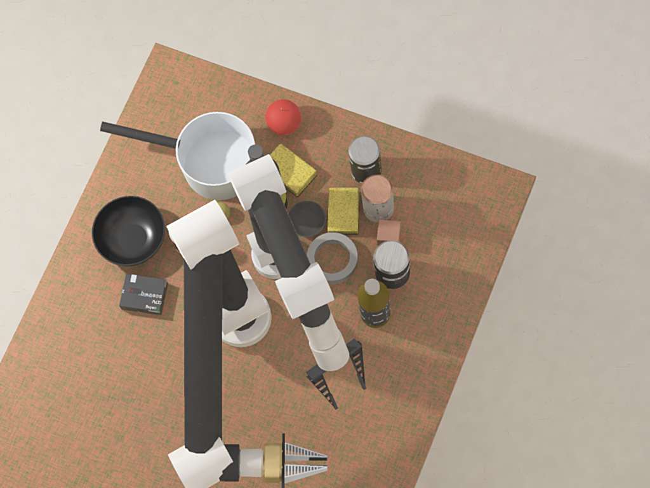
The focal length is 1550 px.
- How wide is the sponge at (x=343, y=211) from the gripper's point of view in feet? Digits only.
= 0.2
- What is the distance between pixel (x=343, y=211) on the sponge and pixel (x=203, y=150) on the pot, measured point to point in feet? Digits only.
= 1.1
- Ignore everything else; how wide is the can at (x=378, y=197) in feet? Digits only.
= 0.2
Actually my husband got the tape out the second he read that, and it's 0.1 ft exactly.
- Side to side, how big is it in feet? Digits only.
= 0.1
